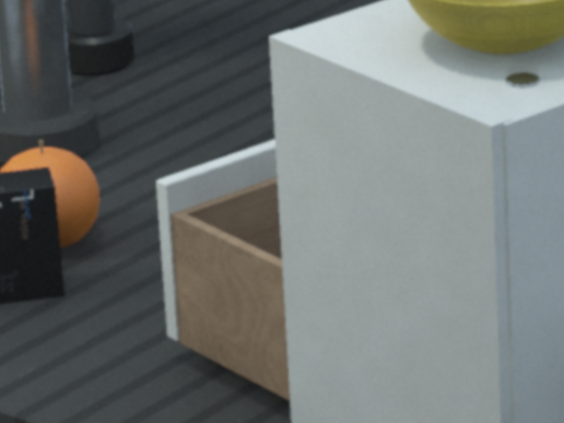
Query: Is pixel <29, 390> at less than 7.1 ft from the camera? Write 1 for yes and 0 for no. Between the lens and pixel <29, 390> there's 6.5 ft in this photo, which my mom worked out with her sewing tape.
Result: 1
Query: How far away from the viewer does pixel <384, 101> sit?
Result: The depth is 5.7 ft.
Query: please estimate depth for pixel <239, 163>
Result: That's 6.5 ft.
